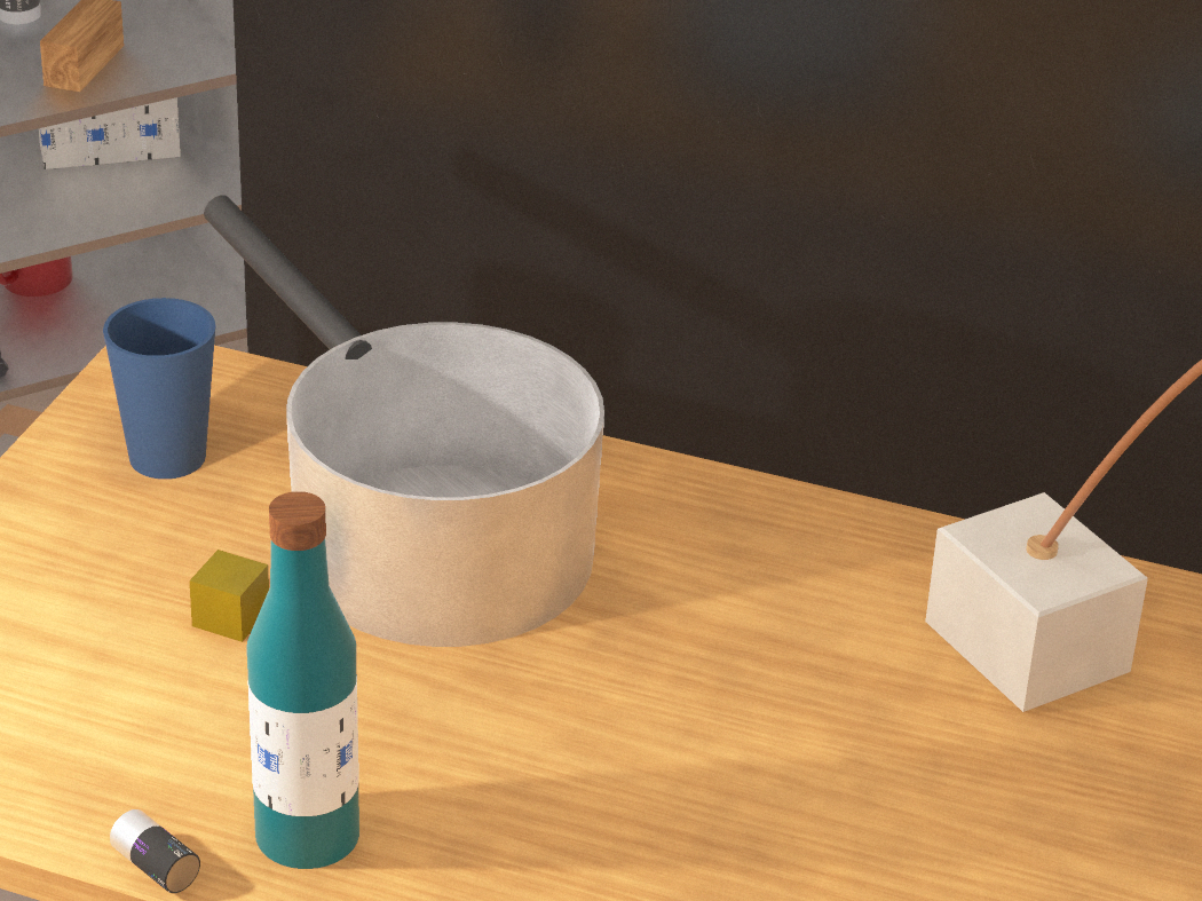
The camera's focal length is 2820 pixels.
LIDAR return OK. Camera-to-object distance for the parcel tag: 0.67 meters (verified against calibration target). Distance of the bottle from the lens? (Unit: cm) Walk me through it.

True span ~ 5.8 cm
Opposite edges: (249, 682), (356, 677)
Span in the image = sqrt((356 - 249)**2 + (682 - 677)**2) = 107 px
Distance from the camera = focal length * true span / span in the image = 2820 * 5.8 / 107 = 152.9 cm
